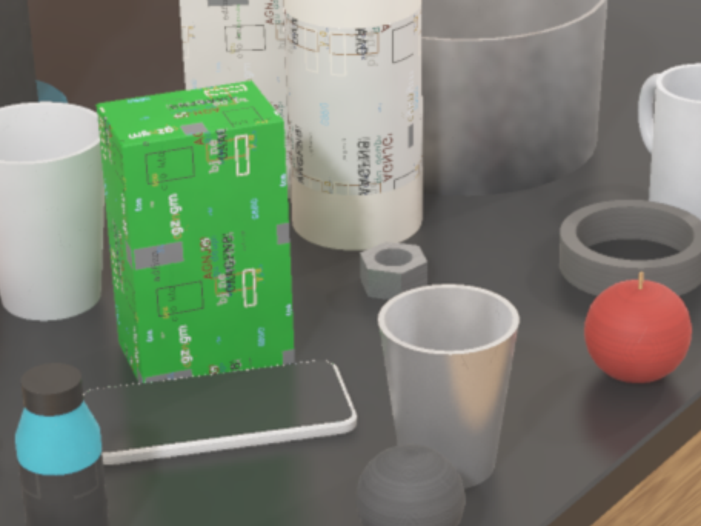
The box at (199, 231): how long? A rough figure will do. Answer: 17 centimeters
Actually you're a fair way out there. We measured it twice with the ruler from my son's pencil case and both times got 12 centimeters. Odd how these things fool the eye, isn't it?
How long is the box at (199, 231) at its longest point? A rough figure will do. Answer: 12 centimeters
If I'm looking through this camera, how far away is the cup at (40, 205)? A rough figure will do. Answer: 89 centimeters
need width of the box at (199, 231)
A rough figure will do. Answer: 8 centimeters
